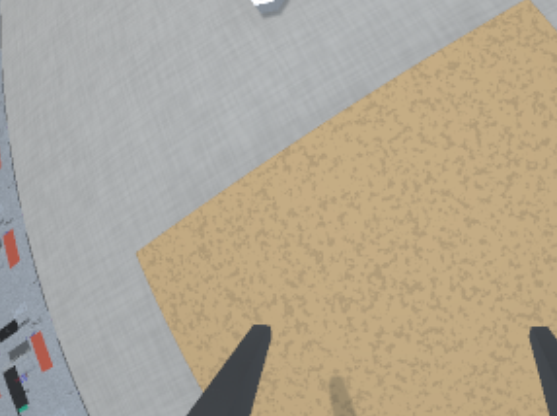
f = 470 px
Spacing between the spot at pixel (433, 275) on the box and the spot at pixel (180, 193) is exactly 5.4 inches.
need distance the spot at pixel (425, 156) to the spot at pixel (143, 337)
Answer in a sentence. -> I get 6.8 inches.
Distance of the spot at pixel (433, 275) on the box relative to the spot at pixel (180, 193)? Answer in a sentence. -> It comes to 5.4 inches.
